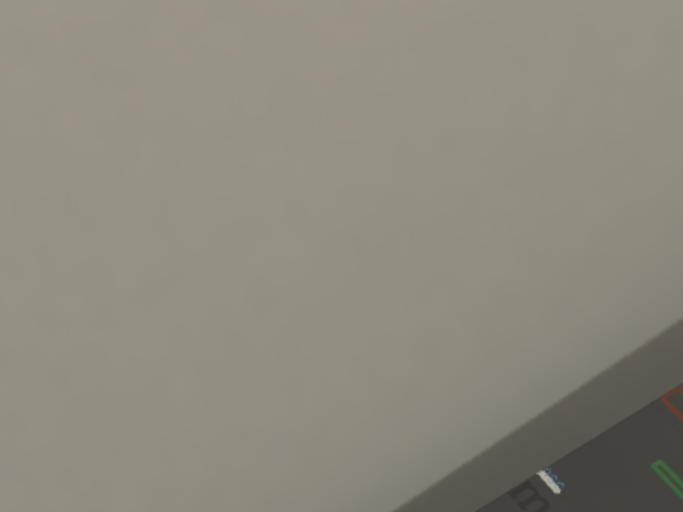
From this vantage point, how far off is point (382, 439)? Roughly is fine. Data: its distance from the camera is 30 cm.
30 cm

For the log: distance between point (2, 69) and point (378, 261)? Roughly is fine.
8 cm

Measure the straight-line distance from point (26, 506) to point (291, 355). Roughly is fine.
4 cm

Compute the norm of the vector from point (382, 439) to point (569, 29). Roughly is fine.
7 cm

